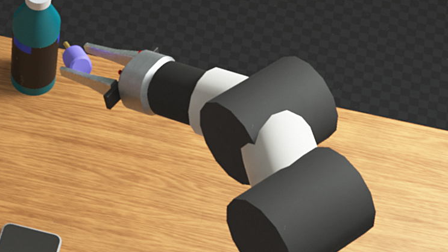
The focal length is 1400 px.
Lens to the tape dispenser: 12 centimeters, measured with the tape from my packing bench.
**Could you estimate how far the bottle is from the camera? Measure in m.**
1.67

